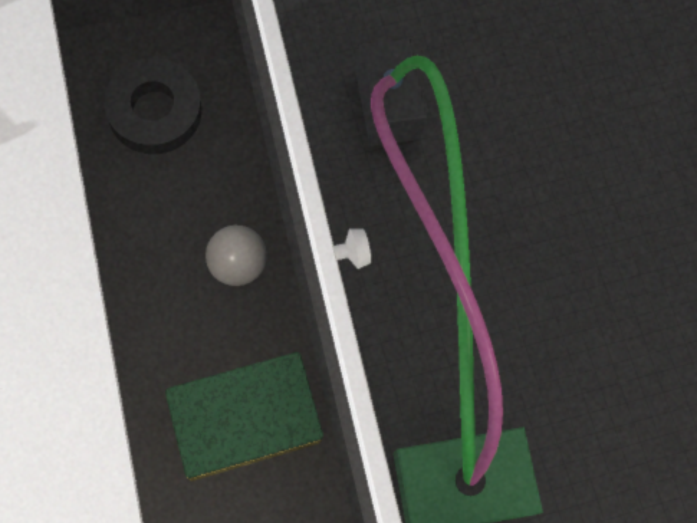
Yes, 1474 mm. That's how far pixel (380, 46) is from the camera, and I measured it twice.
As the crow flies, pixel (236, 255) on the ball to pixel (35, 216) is 175 mm.
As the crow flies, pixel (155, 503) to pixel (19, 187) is 287 mm.
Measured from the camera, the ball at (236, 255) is 941 mm away.
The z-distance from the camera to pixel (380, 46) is 1474 mm.
